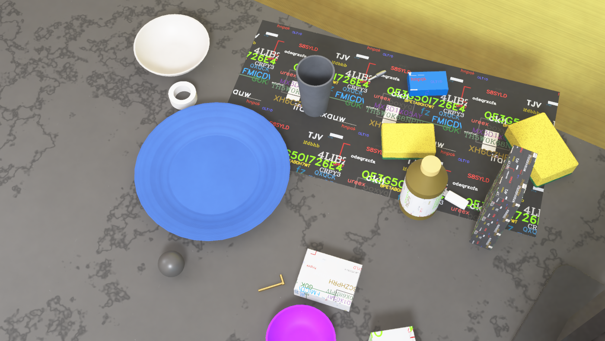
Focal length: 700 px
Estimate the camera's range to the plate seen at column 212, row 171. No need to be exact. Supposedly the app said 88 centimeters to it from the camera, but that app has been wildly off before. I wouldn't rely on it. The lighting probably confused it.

~122 centimeters.

